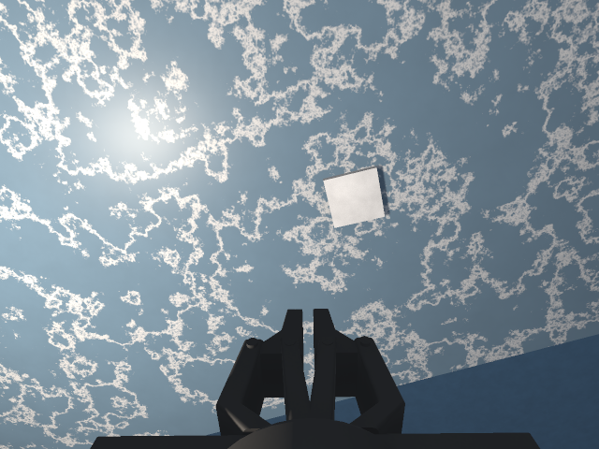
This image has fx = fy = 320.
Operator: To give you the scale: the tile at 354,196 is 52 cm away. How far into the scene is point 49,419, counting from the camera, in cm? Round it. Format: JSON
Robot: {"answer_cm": 77}
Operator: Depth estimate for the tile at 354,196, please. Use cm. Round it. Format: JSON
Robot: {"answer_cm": 52}
